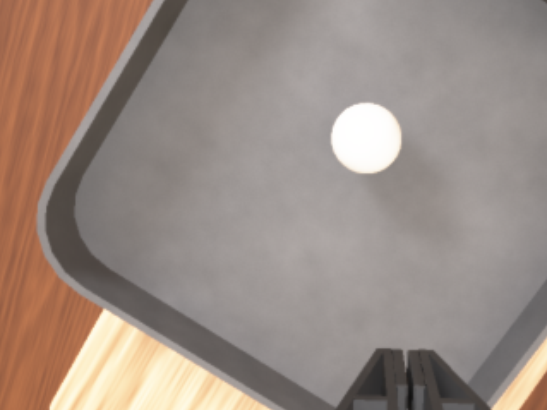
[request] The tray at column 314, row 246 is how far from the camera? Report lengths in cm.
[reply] 38.2 centimeters
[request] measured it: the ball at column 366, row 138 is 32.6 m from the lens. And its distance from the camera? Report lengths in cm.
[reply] 32.6 m can't be right. It looks like about 32.6 centimeters.
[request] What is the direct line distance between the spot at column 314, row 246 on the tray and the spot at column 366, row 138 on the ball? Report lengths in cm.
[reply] 8.7 centimeters
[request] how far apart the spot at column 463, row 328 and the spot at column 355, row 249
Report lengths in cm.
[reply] 8.7 centimeters
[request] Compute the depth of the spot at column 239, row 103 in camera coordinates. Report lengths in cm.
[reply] 37.1 centimeters
